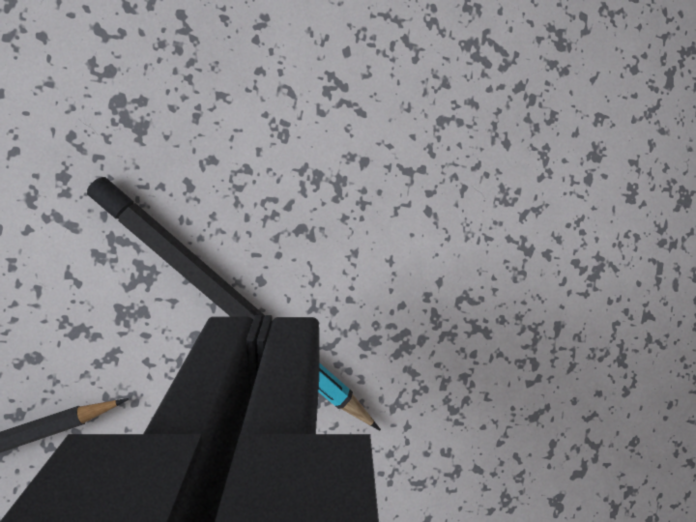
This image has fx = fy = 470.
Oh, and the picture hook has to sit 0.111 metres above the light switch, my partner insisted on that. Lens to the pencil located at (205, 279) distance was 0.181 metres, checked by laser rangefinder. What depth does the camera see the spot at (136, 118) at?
0.182 metres
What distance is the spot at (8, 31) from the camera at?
0.173 metres
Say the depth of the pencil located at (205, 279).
0.181 metres
